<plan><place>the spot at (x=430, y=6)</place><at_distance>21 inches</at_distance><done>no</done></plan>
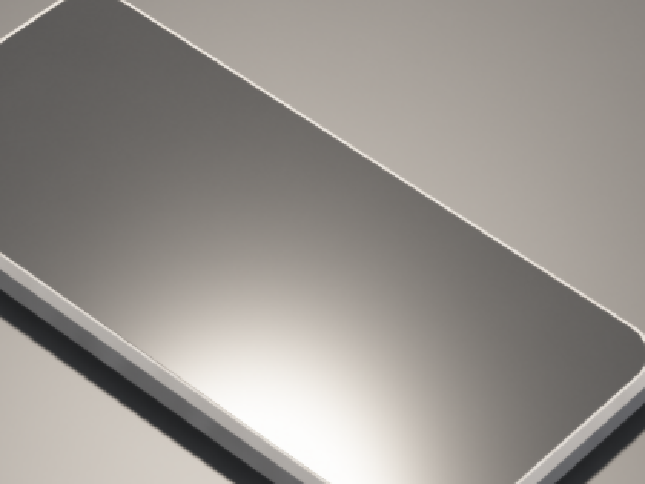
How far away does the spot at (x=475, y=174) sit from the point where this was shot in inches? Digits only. 25.1
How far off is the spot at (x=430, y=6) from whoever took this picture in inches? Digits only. 26.4
